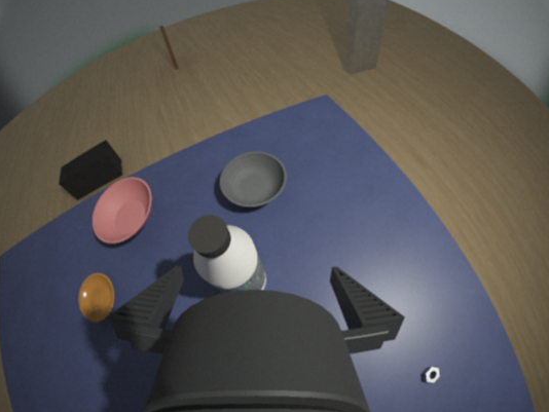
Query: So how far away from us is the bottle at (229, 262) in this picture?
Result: 7.5 inches
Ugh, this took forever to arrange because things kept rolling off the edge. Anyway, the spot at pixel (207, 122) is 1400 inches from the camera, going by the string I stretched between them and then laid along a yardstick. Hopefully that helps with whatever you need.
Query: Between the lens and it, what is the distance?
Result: That 1400 inches doesn't fit this picture. I'd estimate 66.9 inches.
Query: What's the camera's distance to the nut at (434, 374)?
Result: 8.8 inches
